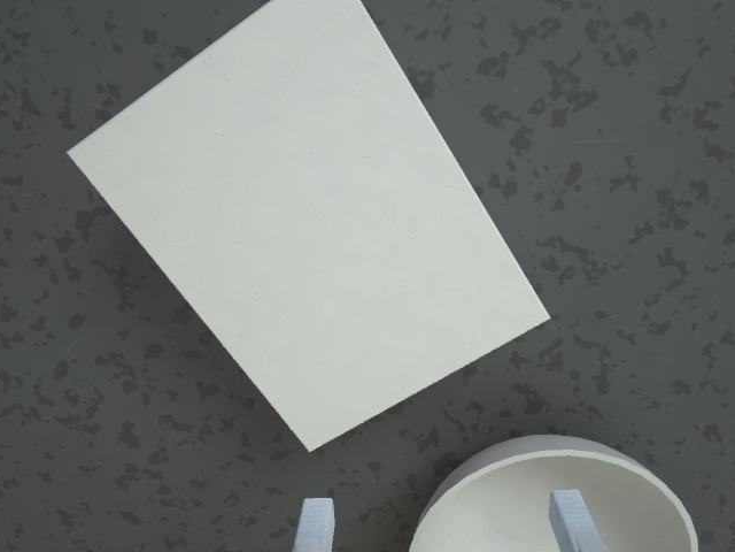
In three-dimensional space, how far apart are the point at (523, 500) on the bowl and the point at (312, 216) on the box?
Roughly 20.2 centimetres

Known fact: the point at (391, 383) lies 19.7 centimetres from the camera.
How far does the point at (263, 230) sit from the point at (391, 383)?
Roughly 6.9 centimetres

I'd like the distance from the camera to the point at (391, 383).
19.7 centimetres

